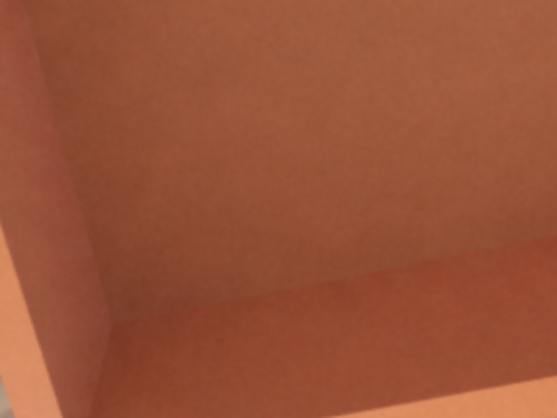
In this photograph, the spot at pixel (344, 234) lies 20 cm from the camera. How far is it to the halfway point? That comes to 10 cm.
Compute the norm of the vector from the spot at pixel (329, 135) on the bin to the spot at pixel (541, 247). I get 6.2 cm.
